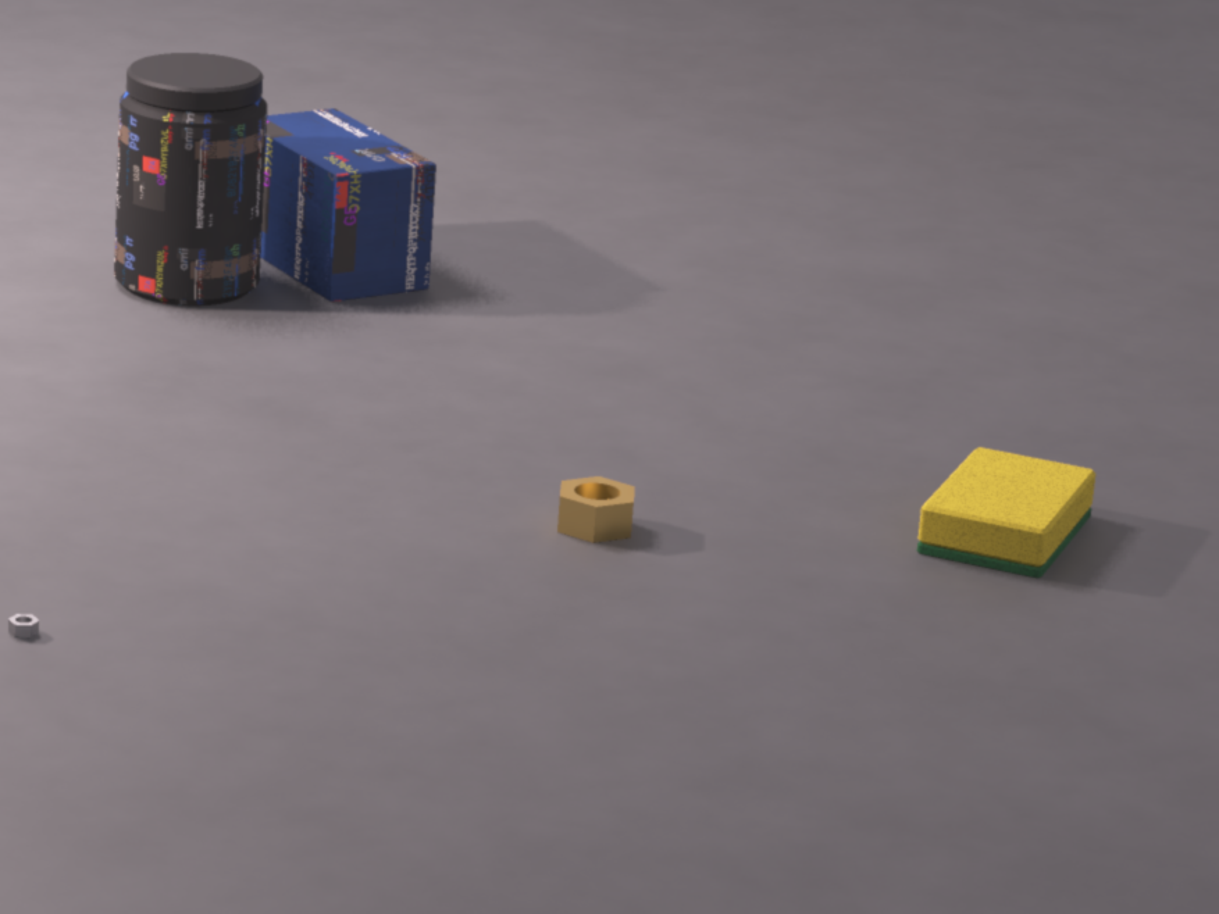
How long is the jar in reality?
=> roughly 0.15 m
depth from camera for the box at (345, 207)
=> roughly 2.45 m
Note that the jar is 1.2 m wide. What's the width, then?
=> That 1.2 m doesn't fit this picture. I'd estimate 0.09 m.
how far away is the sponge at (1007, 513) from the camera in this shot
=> roughly 2.12 m
